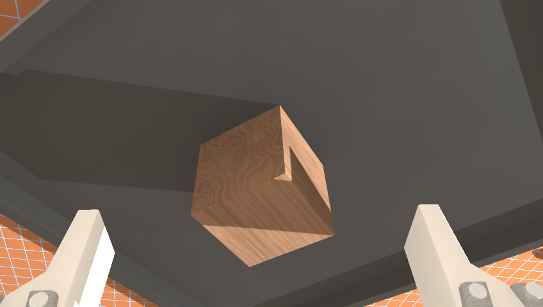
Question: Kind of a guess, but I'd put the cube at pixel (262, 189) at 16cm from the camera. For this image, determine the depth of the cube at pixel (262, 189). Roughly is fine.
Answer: Around 14cm

